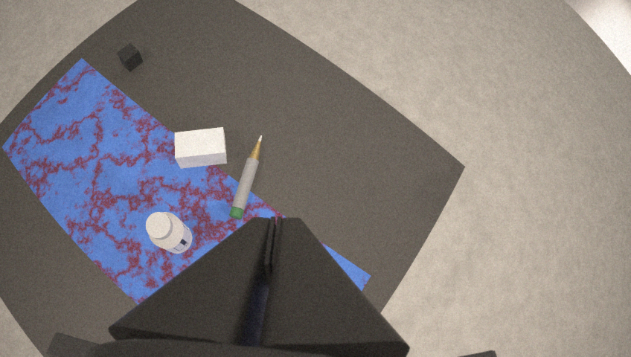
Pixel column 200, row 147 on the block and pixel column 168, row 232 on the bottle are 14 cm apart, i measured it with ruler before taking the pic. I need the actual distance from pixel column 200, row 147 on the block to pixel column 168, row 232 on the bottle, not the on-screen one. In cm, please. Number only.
14
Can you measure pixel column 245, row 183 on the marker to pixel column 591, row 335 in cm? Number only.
234.5
